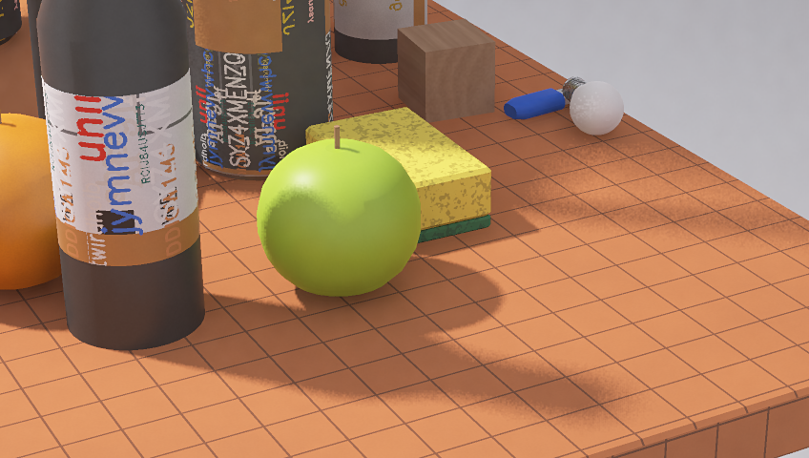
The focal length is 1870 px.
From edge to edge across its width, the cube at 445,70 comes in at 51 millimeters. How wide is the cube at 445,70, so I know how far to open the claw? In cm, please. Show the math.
True span = 5.1 cm (as stated)
There's nothing to calculate: the width is 5.1 cm.
